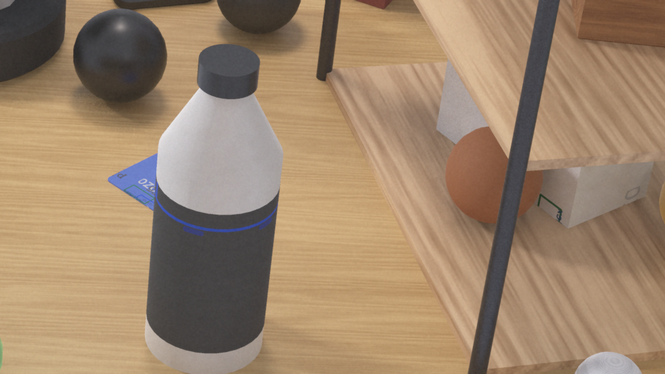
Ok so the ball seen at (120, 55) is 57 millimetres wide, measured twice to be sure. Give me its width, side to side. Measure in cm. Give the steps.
True size = 5.7 cm, as given
No estimate is needed, so the answer is 5.7 cm.
